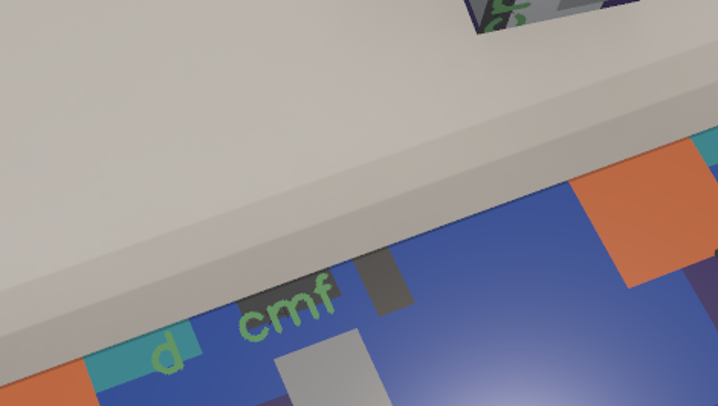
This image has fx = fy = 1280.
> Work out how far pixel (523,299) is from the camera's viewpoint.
approximately 20.1 centimeters
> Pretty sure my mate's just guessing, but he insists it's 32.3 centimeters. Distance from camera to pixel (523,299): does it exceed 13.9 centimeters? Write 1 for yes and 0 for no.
1
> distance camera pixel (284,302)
approximately 19.7 centimeters
